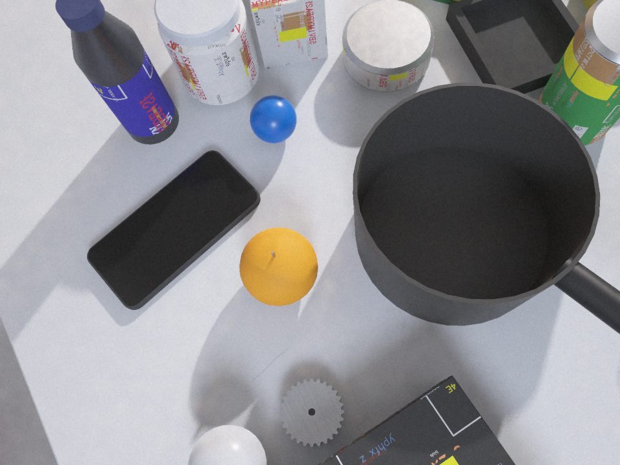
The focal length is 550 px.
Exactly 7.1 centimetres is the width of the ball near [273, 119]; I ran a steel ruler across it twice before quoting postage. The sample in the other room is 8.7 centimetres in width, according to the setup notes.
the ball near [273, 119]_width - 7.1 centimetres.
